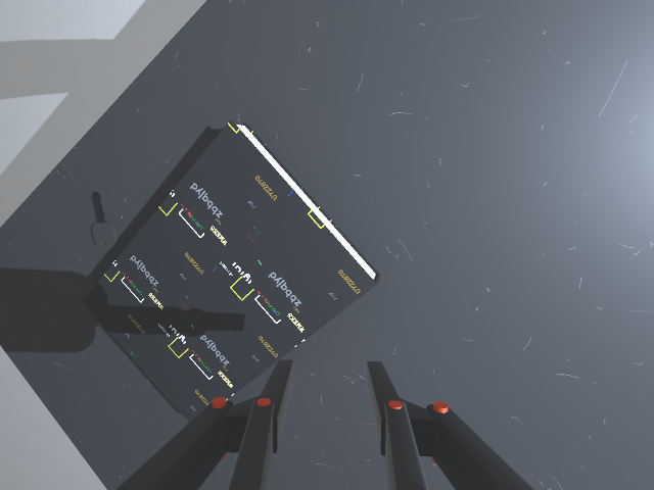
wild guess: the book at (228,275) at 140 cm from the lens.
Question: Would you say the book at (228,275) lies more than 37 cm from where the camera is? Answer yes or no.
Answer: No

